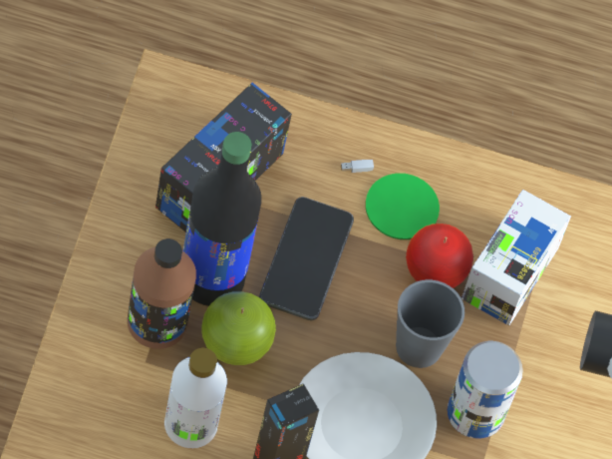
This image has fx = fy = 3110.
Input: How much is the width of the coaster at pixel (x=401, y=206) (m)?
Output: 0.08
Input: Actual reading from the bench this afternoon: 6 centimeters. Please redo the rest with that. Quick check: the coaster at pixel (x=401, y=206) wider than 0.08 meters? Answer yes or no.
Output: No
